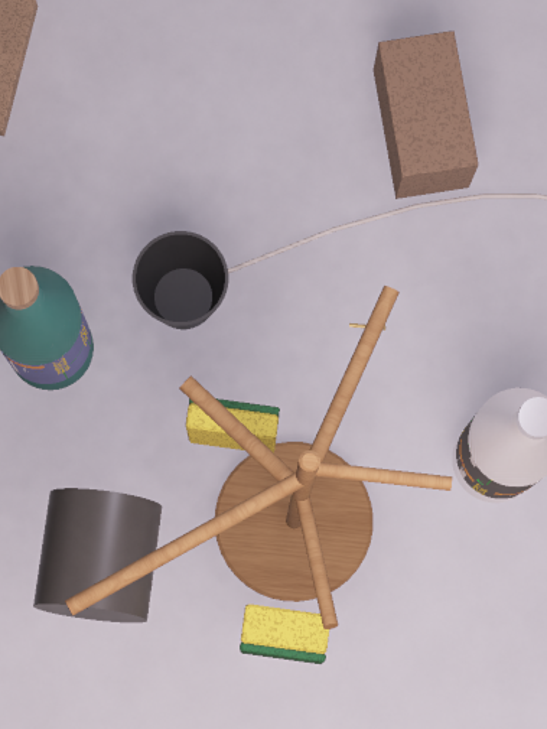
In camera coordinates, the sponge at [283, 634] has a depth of 1.68 metres.
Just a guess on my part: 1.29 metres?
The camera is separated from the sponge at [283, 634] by 1.68 metres.
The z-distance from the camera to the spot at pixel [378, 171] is 2.02 metres.
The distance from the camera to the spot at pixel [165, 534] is 1.97 metres.
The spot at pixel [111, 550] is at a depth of 1.63 metres.
